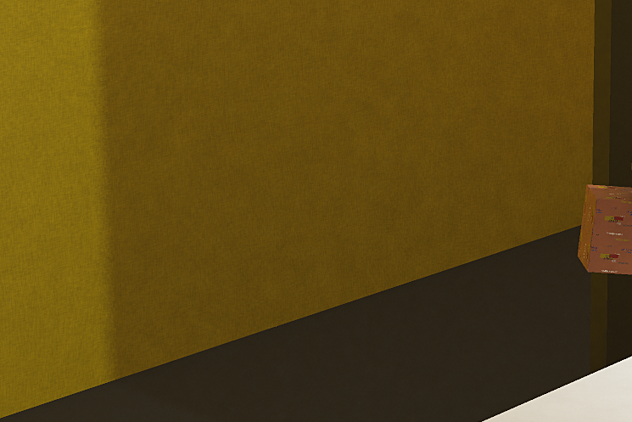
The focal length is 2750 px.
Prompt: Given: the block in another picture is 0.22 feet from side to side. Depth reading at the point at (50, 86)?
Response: Somewhere near 19.4 feet.

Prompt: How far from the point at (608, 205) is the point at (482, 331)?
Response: Roughly 9.8 feet.

